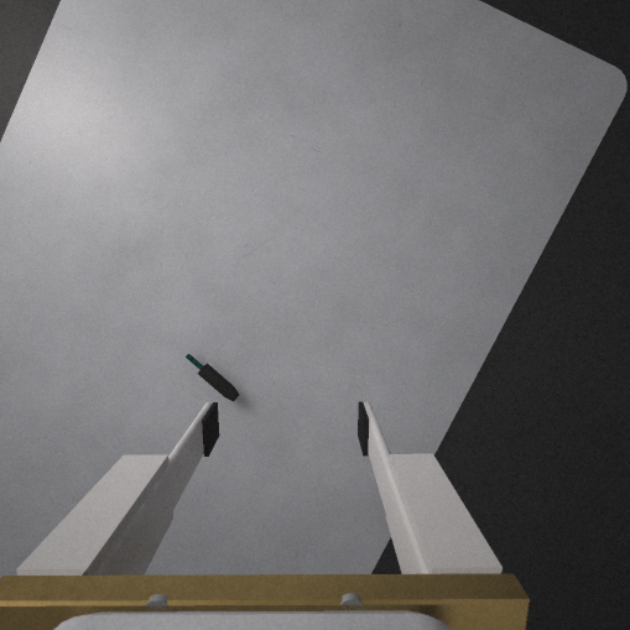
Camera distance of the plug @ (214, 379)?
23.5 cm.
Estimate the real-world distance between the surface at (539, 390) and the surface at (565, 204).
12.5 cm.
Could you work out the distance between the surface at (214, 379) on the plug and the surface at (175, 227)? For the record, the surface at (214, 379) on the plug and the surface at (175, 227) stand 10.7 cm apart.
10.7 cm.
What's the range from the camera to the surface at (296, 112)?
23.6 cm.
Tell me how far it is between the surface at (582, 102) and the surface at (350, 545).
33.4 cm.
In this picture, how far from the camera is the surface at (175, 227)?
24.1 cm.
